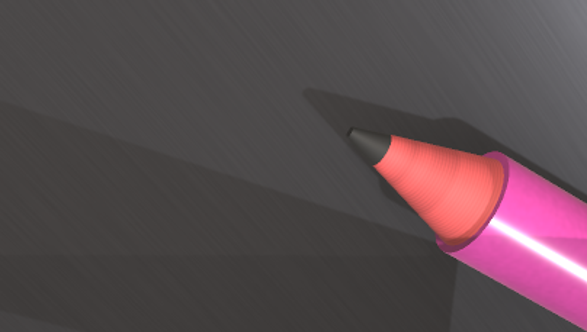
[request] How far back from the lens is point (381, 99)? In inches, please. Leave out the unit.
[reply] 4.5
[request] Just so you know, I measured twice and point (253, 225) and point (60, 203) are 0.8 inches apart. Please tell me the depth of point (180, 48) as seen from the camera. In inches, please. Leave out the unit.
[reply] 4.3
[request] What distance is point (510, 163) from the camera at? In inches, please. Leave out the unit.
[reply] 4.3
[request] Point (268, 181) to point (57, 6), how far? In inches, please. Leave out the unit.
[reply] 1.1
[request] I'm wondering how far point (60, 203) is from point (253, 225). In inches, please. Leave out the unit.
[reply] 0.8
